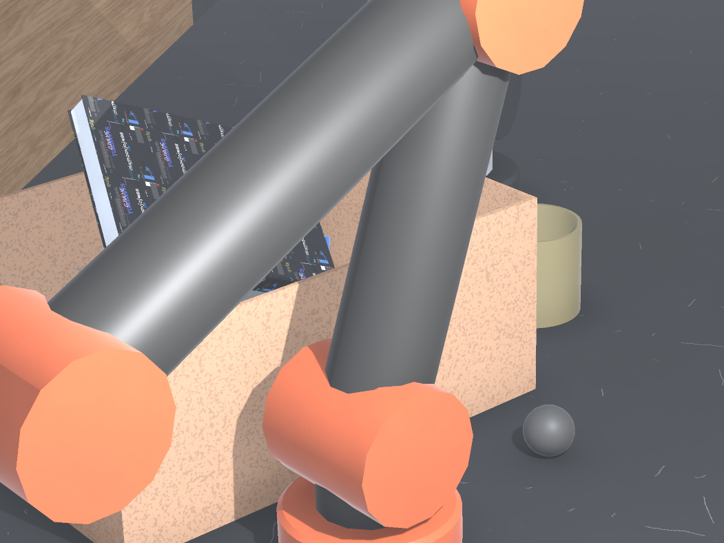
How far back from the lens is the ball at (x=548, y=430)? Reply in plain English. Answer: I'd estimate 1.46 meters.
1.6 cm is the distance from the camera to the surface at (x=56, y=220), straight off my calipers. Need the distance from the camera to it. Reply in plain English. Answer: That 1.6 cm doesn't fit this picture. I'd estimate 1.59 meters.
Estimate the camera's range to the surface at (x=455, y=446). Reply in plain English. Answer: About 1.32 meters from the camera.
